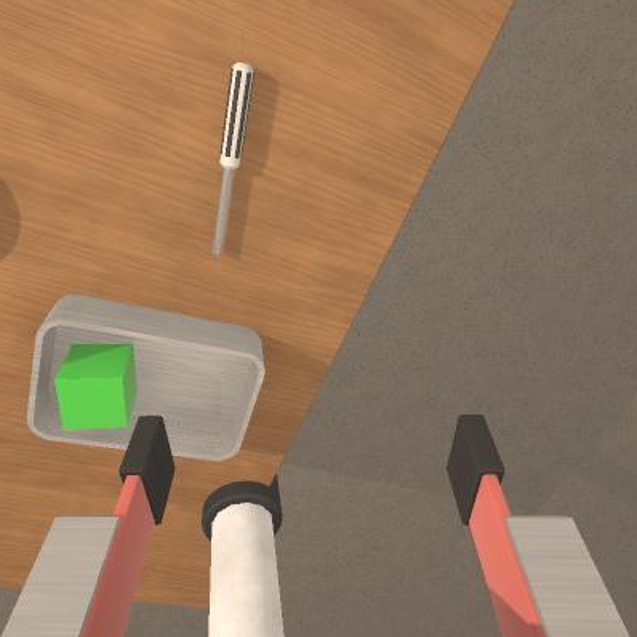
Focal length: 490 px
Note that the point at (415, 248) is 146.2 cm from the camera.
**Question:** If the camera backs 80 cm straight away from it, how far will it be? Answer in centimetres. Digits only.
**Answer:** 226.2

